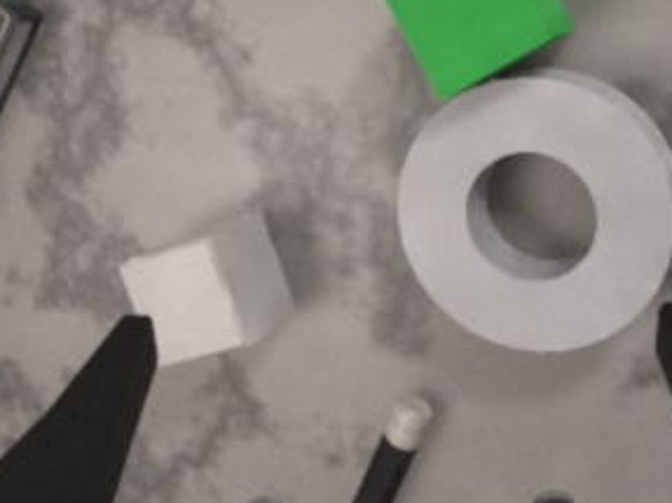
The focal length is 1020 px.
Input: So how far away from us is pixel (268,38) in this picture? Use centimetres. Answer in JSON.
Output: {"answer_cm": 27.9}
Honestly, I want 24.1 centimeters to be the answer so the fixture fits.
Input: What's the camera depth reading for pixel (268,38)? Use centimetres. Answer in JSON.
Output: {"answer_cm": 27.9}
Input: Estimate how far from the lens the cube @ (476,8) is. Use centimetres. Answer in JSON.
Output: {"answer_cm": 22.4}
